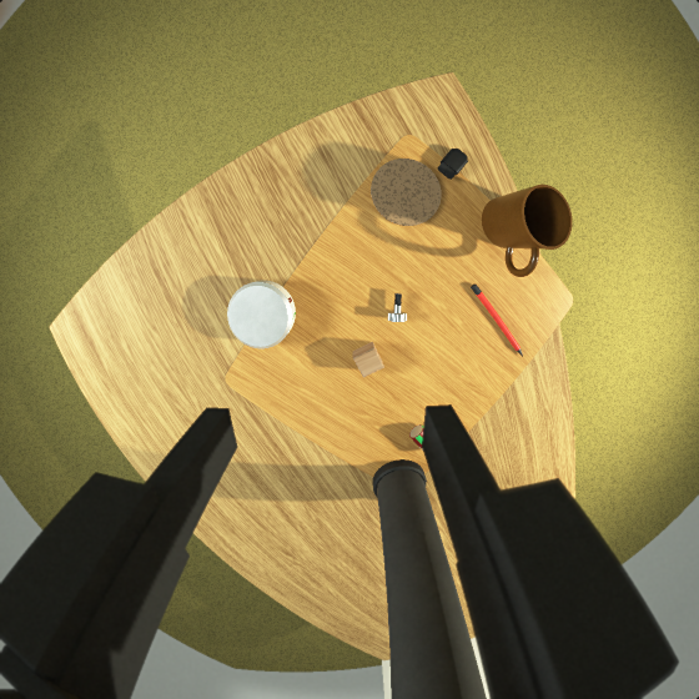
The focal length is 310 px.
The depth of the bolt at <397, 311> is 15.1in.
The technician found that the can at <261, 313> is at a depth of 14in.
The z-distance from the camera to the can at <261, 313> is 14in.
